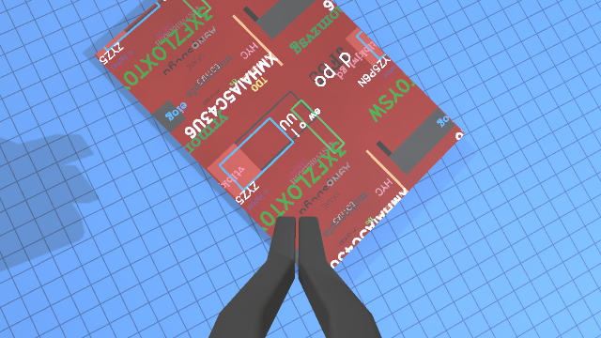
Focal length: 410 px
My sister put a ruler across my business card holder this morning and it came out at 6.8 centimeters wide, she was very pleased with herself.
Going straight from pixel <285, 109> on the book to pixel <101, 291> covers 14.7 centimeters.
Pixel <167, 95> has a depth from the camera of 23.5 centimeters.
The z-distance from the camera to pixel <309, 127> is 23.9 centimeters.
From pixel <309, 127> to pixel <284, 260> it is 13.2 centimeters.
